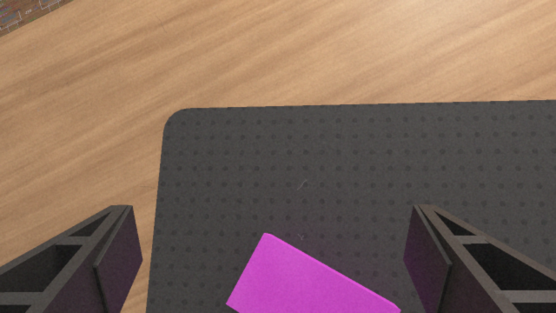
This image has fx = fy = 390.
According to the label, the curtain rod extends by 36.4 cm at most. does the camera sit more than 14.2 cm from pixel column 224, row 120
yes
